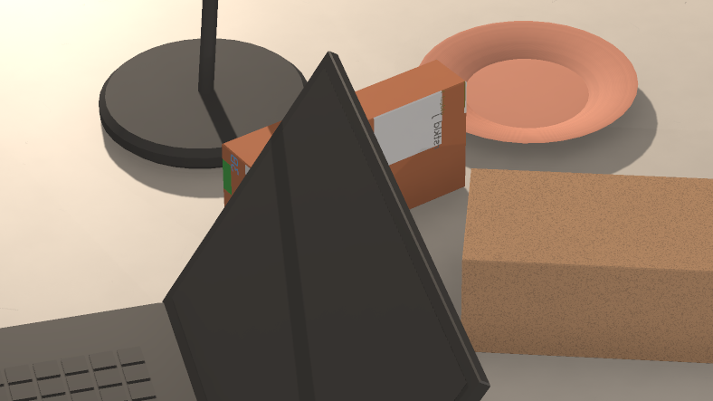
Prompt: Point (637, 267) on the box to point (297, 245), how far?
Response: 0.23 m

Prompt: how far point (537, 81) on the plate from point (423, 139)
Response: 0.19 m

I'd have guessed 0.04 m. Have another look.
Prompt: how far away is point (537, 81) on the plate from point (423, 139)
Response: 0.19 m

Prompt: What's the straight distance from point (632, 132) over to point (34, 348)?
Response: 0.5 m

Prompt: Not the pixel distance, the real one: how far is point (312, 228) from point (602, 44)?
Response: 0.47 m

